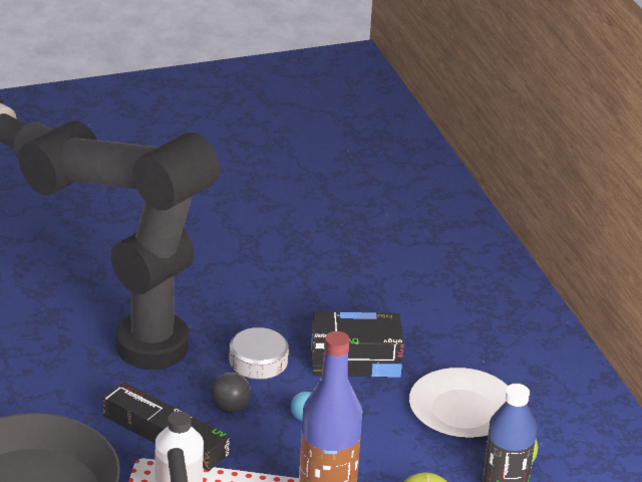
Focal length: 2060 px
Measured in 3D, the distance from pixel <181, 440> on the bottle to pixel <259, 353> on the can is 31 cm.
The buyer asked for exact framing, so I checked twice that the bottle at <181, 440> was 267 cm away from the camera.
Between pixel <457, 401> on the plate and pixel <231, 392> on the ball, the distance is 33 cm.
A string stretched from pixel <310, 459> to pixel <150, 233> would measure 42 cm.
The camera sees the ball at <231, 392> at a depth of 286 cm.
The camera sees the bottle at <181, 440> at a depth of 267 cm.
